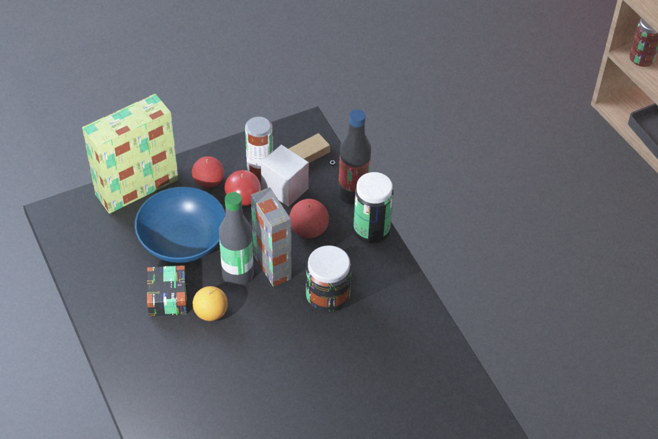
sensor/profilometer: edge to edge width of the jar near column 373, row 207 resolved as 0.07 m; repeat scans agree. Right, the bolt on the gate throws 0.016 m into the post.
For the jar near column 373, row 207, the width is 0.07 m.
